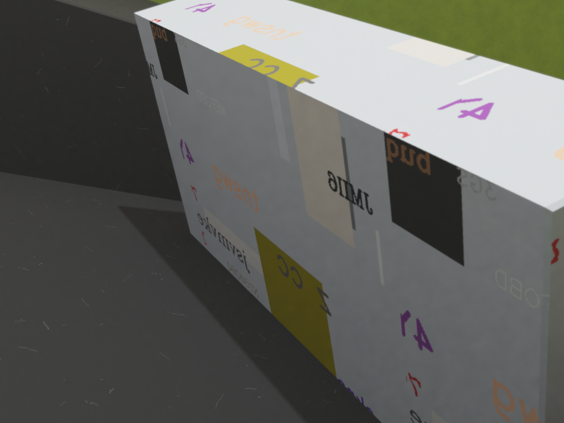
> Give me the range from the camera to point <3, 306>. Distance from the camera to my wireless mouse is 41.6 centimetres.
19.1 centimetres
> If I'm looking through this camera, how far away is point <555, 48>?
354.1 centimetres
